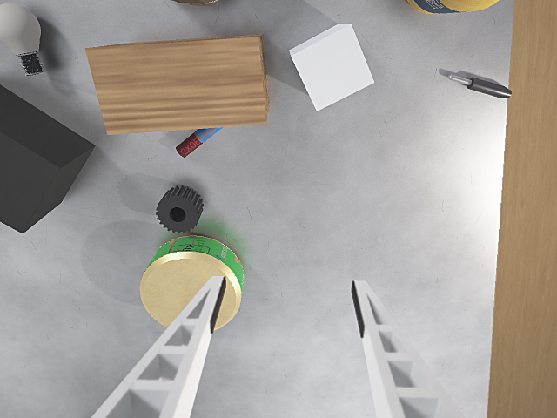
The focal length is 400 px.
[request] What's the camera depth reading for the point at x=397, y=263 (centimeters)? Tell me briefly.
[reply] Depth: 36.9 cm.
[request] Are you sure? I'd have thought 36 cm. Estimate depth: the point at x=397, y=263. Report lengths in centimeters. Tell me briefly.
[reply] About 36.9 cm.
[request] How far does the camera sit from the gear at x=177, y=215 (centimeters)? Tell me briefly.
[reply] Estimated at 33.9 cm.
